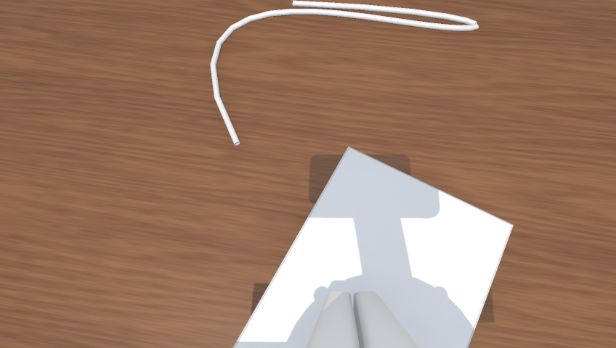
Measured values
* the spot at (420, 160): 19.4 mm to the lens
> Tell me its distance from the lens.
I think there's been a mix-up: it looks like 19.4 cm, not 19.4 mm.
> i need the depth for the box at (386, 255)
roughly 11.6 cm
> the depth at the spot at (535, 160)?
roughly 19.2 cm
